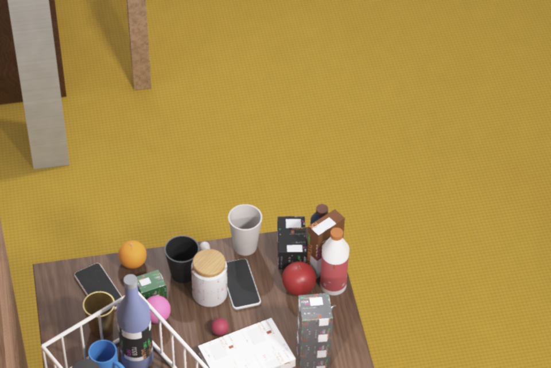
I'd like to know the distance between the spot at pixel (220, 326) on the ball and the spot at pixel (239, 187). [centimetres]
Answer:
163 cm
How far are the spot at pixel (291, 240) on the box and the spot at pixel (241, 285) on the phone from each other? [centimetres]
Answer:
16 cm
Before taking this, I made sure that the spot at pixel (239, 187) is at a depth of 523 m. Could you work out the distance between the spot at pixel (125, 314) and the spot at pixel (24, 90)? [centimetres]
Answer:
171 cm
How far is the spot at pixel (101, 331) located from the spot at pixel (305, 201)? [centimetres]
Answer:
173 cm
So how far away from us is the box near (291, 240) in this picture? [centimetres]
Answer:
378 cm
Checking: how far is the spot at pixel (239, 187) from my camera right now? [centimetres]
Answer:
It looks closer to 523 cm, so I'd double-check that 523 m.
